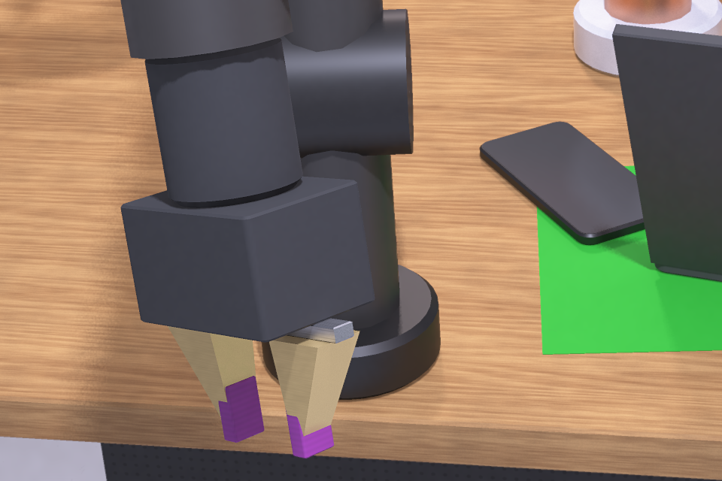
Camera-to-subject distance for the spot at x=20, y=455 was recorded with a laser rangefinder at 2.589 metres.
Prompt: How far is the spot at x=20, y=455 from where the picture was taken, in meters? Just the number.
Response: 2.589

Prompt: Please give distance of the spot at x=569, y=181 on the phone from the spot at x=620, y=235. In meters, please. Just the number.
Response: 0.067

